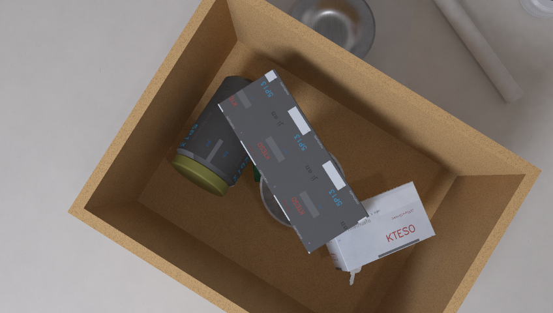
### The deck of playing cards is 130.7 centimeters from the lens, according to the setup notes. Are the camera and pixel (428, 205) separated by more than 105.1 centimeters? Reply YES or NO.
NO

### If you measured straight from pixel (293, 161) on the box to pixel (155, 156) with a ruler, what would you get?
Roughly 23.4 centimeters

